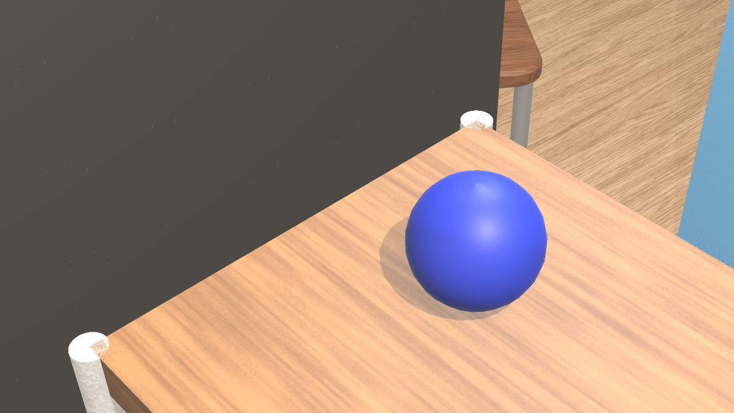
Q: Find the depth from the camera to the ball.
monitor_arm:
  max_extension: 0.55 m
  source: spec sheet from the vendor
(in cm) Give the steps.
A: Actual size ≈ 3.8 cm
Opposite edges: (405, 241), (546, 241)
Size in pixels = 546 - 405 = 141 px
Focal length ≈ 1070 px
Depth = focal length * actual size / size in pixels = 1070 * 3.8 / 141 = 28.8 cm
